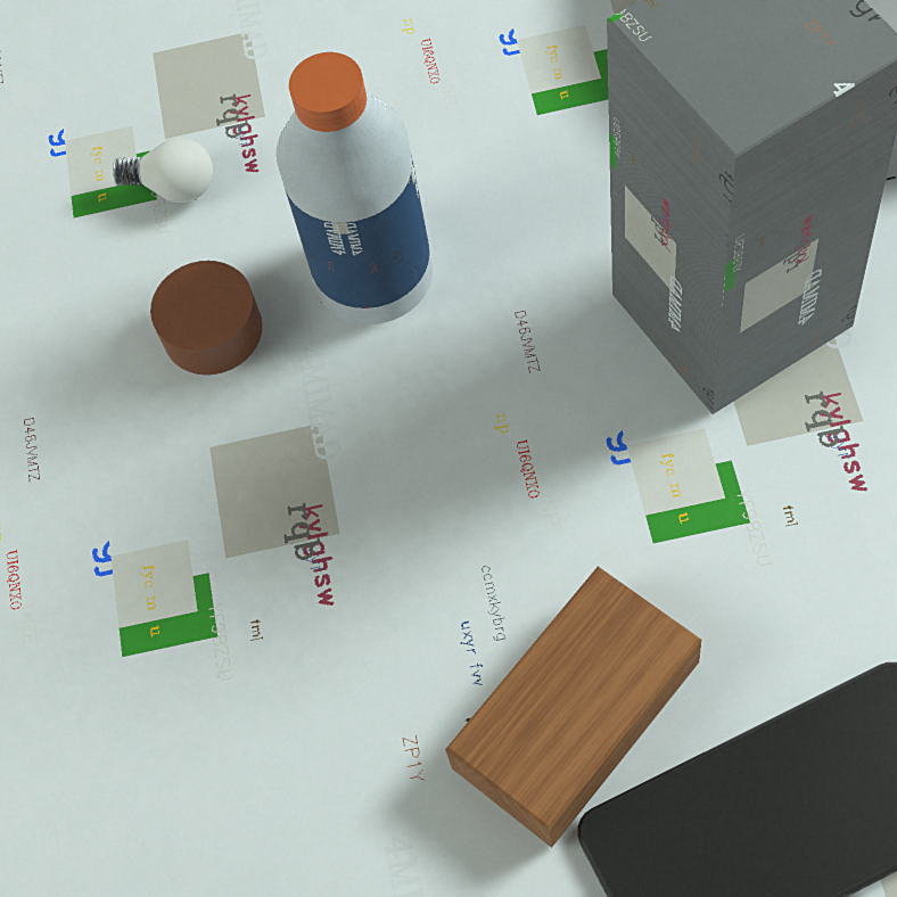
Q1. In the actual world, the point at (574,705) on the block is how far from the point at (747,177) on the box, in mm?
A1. 217 millimetres

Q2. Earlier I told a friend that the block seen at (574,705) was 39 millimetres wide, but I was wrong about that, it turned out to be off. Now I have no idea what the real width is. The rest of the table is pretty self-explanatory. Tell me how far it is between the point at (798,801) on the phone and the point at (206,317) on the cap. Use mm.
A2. 335 millimetres

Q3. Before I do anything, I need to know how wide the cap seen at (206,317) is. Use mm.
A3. 47 millimetres

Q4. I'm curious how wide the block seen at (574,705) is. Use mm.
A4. 55 millimetres

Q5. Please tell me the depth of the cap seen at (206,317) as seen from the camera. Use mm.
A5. 793 millimetres

